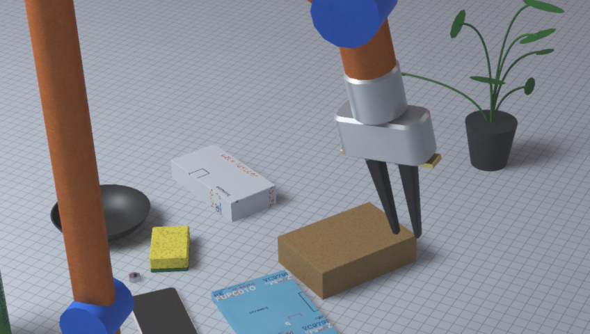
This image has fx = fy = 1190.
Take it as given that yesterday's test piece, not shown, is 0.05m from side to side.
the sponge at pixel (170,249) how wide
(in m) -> 0.06
